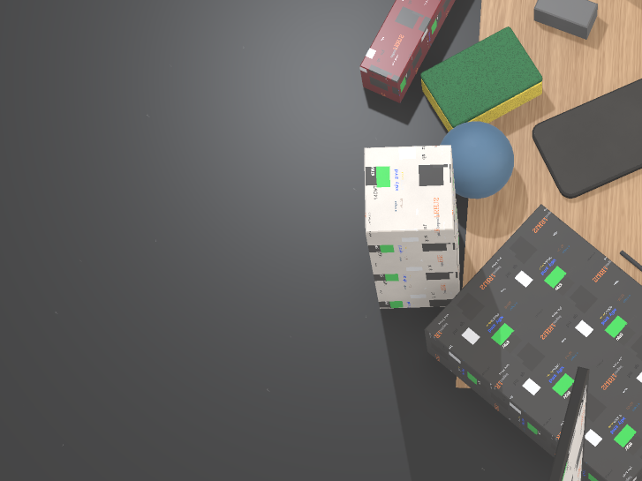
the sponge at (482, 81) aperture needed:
0.06 m
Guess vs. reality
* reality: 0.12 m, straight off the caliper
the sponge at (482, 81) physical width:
0.12 m
